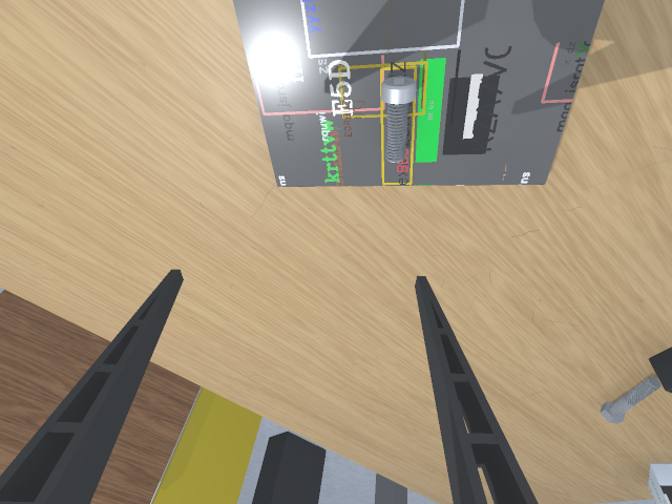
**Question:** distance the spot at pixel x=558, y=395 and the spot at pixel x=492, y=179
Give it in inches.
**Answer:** 12.4 in.

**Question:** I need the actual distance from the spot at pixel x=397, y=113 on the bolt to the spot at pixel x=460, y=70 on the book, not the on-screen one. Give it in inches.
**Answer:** 1.5 in.

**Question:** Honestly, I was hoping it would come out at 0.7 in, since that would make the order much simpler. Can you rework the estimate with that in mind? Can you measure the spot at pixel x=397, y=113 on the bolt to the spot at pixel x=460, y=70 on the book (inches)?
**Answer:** 1.5 in.

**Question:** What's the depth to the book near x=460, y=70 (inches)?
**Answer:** 7.7 in.

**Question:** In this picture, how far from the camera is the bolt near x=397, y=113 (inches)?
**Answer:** 8 in.

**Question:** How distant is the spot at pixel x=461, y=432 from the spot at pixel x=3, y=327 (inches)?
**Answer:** 60.7 in.

